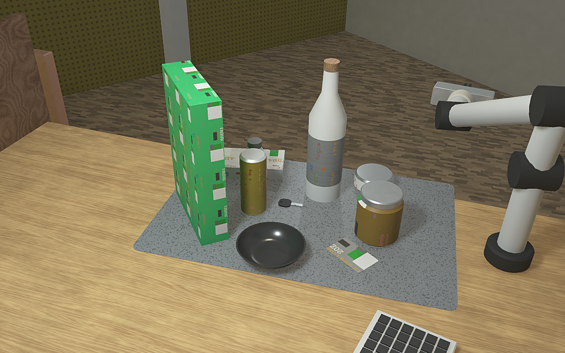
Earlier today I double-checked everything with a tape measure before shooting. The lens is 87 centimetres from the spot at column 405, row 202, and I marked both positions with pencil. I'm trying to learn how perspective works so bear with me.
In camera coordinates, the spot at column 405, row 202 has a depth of 87 centimetres.
